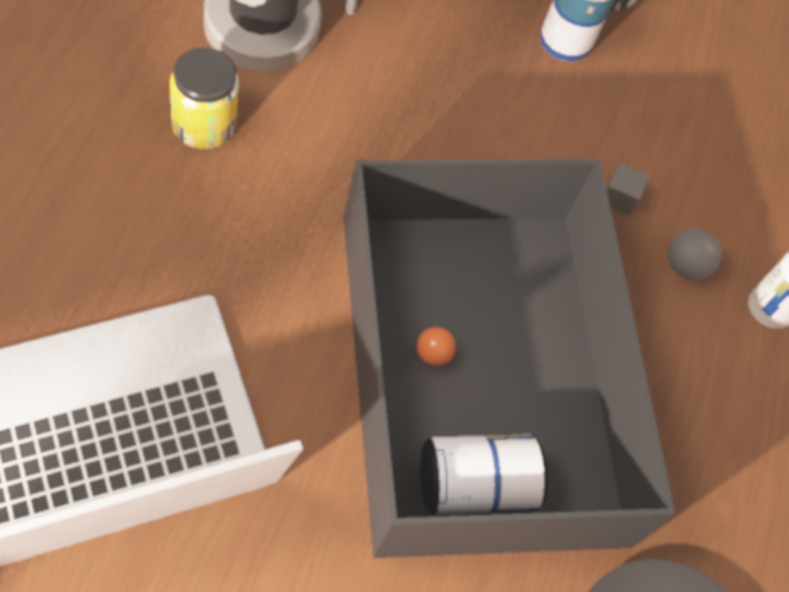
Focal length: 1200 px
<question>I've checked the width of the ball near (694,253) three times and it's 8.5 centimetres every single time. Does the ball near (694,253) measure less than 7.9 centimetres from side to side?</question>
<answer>No.</answer>
